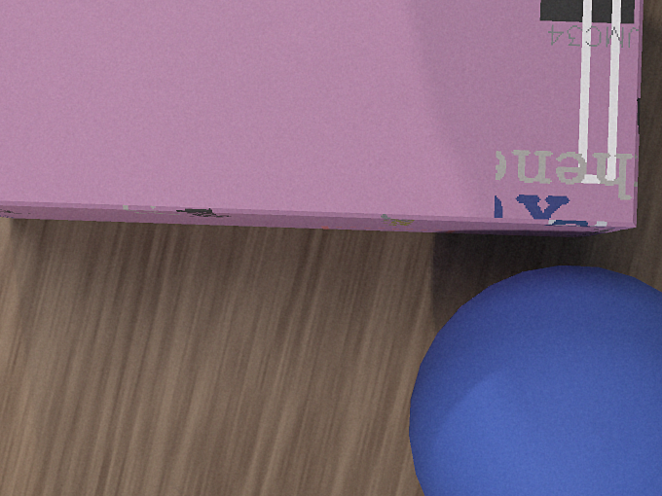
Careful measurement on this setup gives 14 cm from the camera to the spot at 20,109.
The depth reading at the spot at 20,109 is 14 cm.
